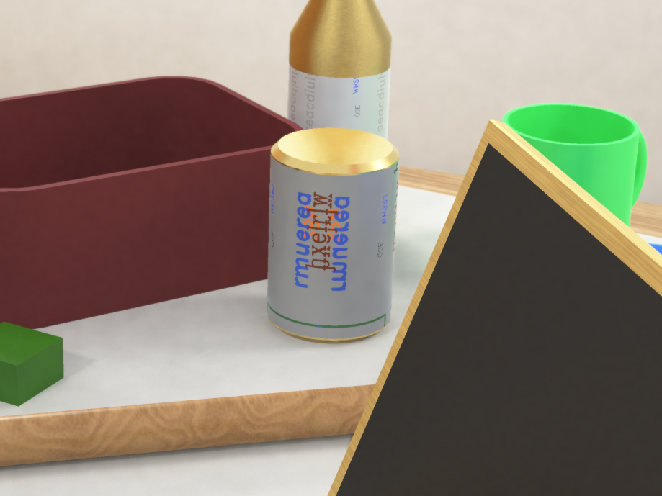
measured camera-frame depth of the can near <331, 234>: 998 mm.
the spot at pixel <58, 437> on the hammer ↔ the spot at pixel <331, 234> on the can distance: 211 mm.
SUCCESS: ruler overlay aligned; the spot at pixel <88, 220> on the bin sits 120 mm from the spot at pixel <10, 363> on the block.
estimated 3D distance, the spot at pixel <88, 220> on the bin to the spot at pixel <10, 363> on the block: 120 mm.
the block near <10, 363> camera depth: 900 mm.
